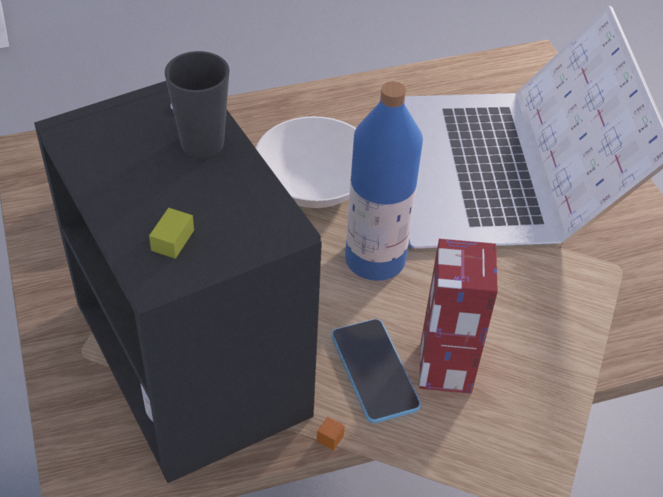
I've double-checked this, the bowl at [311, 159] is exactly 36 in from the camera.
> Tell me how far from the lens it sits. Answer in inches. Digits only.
36
